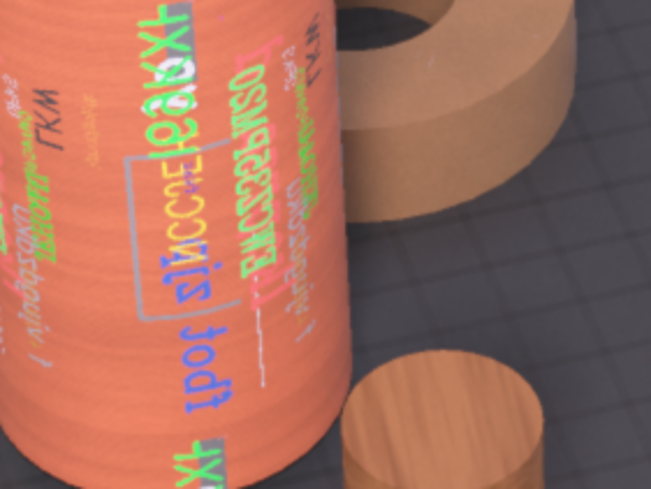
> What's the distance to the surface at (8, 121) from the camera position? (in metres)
About 0.724 m.
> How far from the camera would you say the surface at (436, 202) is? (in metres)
About 0.813 m.
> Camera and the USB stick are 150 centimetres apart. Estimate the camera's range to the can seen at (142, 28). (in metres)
About 0.704 m.
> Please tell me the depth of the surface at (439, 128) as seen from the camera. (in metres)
About 0.803 m.
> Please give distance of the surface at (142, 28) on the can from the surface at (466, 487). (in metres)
About 0.074 m.
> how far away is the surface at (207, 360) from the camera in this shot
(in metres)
About 0.747 m.
